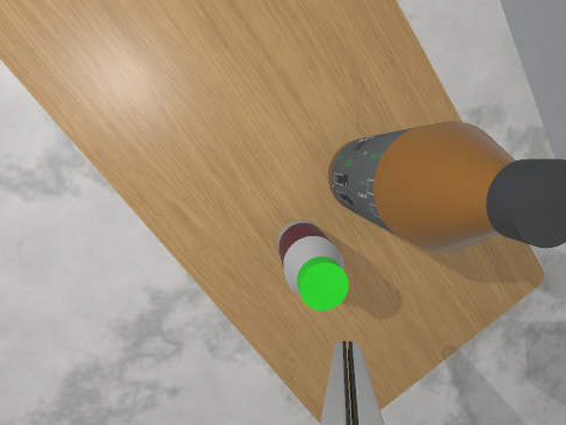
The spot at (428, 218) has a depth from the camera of 14.2 cm.
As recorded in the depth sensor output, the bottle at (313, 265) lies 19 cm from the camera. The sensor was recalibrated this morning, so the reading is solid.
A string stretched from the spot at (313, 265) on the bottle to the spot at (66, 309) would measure 22.3 cm.
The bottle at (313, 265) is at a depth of 19 cm.
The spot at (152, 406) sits 30.9 cm from the camera.
